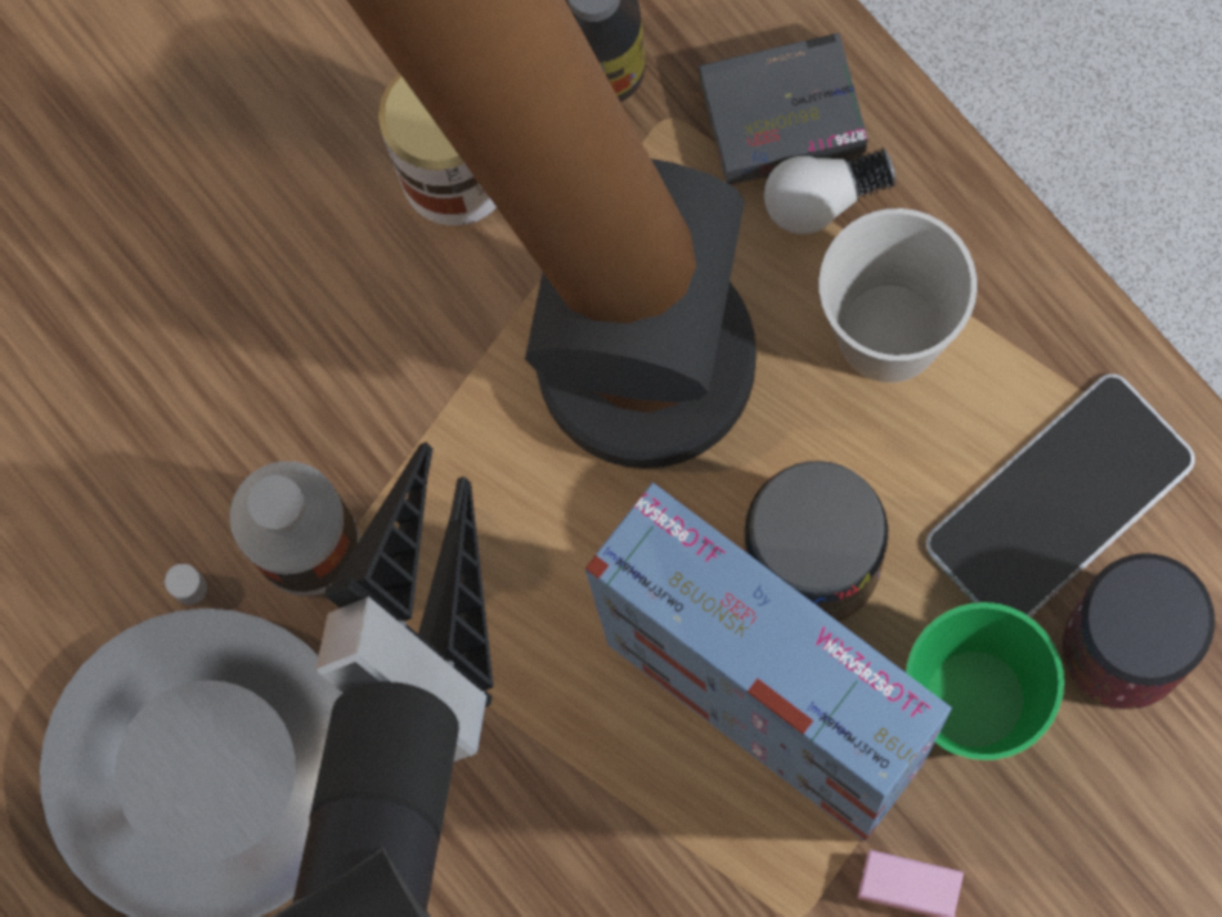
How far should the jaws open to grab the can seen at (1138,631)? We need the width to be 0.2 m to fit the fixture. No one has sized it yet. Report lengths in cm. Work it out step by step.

Distance from the camera ≈ 170.0 cm
Opposite edges: (1090, 584), (1185, 678)
Size in pixels = √((1185 − 1090)² + (678 − 584)²) = 134 px
Focal length ≈ 3100 px
True size = distance from the camera × size in pixels / focal length = 170.0 × 134 / 3100 = 7.3 cm
